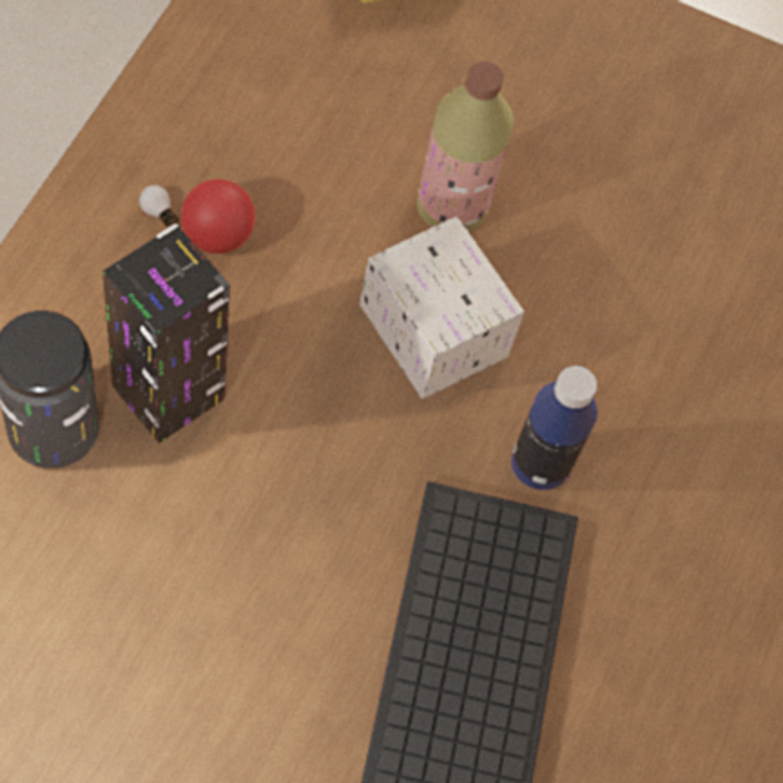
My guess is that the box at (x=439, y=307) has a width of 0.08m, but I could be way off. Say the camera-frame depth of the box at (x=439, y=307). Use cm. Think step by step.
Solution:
Real size: about 11.5 cm
Opposite edges: (385, 342), (493, 270)
Apparent size = sqrt((493 - 385)^2 + (342 - 270)^2) = 130 px
Focal length: about 1700 px
Distance = focal length * real size / apparent size = 1700 * 11.5 / 130 = 150.4 cm
